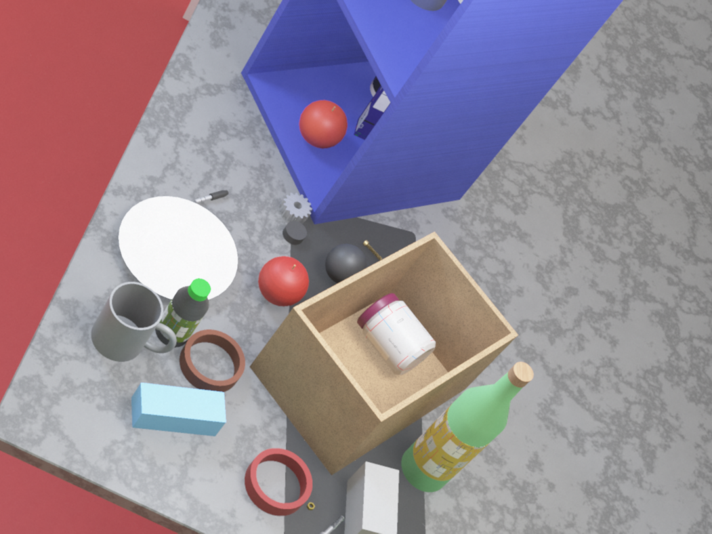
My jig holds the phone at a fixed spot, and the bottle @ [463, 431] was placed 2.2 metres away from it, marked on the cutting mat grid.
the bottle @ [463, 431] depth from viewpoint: 2.2 metres.
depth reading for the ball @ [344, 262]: 2.4 metres.
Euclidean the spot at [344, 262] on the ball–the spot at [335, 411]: 0.3 metres.
